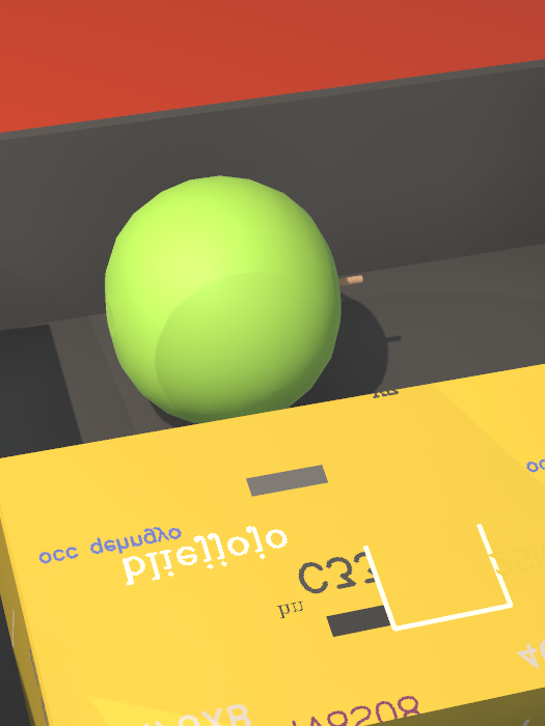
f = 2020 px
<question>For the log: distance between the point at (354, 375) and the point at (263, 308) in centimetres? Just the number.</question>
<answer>7.9</answer>
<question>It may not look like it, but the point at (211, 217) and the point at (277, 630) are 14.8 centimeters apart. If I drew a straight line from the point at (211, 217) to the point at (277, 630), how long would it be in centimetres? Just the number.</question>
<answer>14.8</answer>
